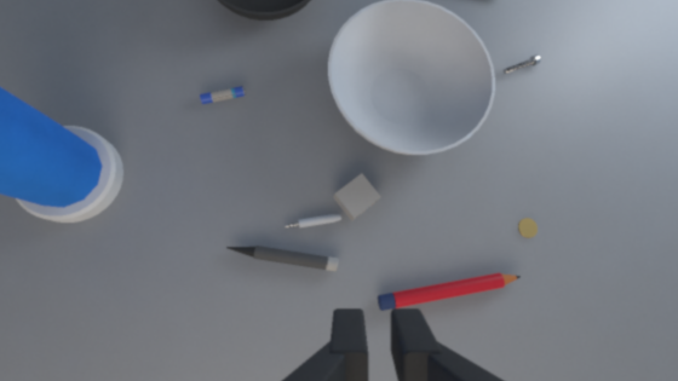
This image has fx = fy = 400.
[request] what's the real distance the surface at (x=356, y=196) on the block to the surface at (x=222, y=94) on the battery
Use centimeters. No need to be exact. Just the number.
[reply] 17
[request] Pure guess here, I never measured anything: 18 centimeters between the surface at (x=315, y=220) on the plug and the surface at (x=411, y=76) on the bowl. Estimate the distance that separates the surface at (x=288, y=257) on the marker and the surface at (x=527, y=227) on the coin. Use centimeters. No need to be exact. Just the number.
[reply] 25
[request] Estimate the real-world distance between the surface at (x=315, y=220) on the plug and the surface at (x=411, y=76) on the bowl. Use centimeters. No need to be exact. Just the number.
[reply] 19
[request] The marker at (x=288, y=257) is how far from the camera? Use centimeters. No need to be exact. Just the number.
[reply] 38
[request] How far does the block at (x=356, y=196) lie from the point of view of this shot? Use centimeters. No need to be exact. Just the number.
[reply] 39
